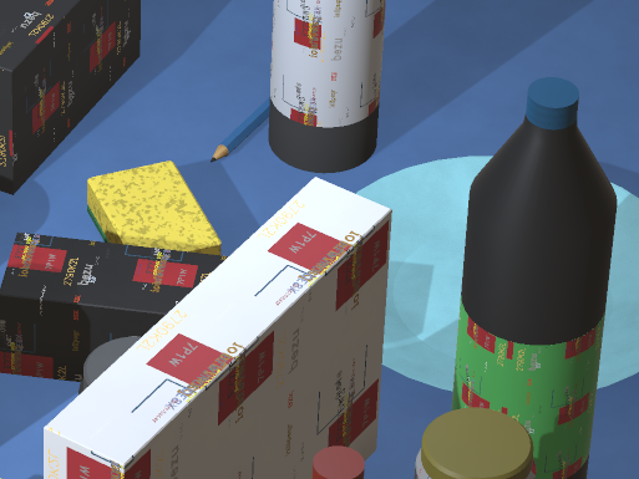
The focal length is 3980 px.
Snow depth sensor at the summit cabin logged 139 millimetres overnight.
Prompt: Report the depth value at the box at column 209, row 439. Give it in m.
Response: Approx. 2.31m

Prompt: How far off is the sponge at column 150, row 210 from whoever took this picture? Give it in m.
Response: Approx. 2.67m

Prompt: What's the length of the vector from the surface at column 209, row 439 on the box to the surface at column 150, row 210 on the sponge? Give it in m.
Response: Approx. 0.39m

